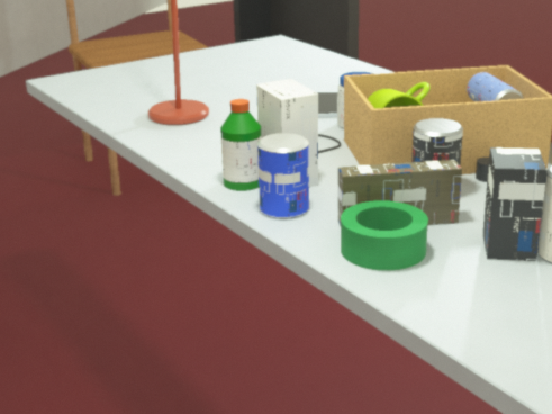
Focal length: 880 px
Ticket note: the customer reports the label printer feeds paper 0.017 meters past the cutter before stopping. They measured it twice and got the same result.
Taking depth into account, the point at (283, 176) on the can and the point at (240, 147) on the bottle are 0.13 meters apart.
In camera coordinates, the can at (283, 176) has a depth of 1.25 meters.
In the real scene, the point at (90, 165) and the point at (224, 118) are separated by 1.77 meters, point to point.
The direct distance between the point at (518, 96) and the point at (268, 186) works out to 0.46 meters.
